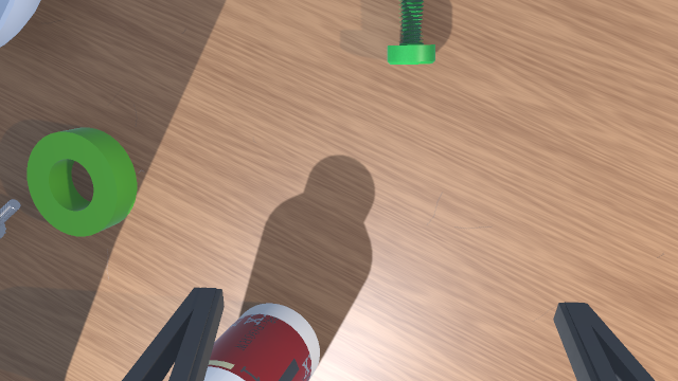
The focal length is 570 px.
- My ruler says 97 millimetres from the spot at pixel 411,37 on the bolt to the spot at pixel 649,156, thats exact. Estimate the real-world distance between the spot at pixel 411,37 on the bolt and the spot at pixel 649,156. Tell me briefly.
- 97 millimetres, going by the figure you gave.
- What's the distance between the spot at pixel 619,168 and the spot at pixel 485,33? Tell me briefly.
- I get 71 millimetres.
